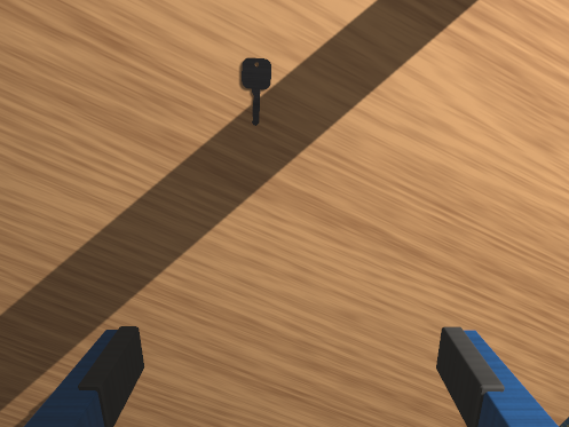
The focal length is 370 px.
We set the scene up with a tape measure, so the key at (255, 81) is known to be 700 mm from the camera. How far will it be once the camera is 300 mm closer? 400 mm
